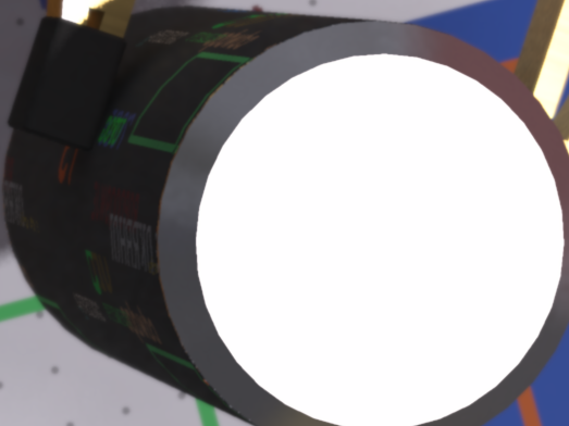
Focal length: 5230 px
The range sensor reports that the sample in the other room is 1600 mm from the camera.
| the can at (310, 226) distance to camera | 625 mm |
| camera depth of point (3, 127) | 888 mm |
